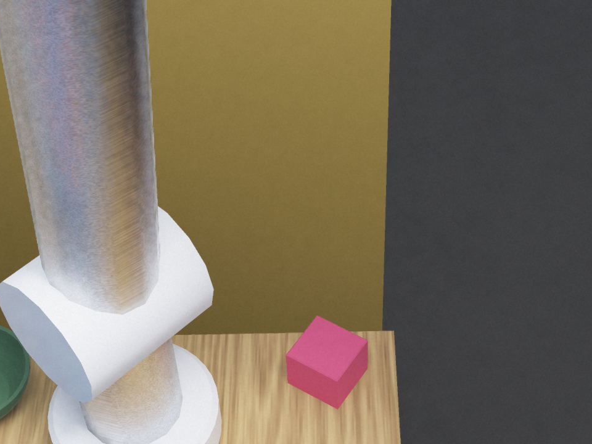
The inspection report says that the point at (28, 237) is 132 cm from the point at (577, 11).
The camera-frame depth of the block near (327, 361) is 76 cm.
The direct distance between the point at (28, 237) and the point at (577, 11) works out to 132 cm.
